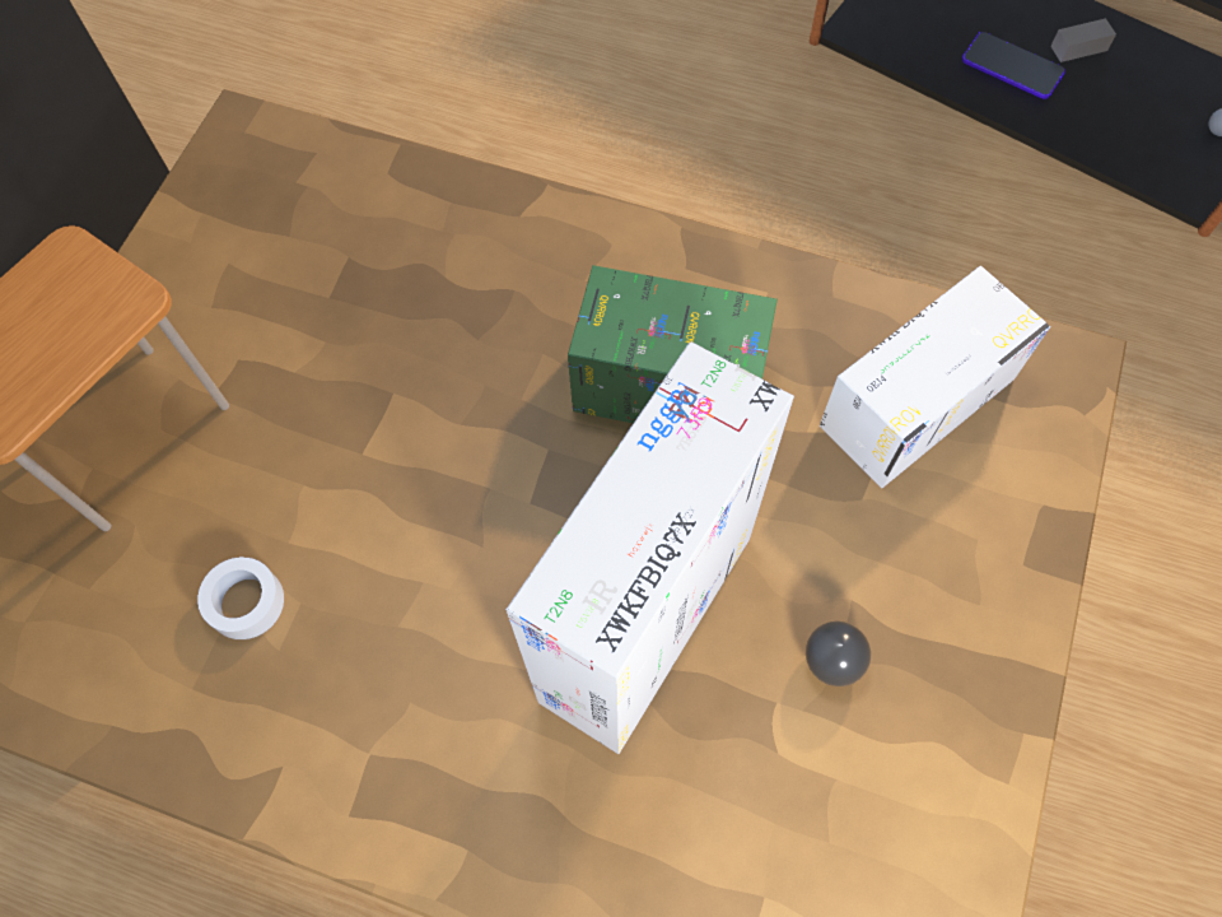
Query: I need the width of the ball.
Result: Probably around 0.038 meters.
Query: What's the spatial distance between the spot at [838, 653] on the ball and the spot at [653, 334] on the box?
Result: It comes to 0.228 meters.
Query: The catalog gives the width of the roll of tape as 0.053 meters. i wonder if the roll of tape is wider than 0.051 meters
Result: yes
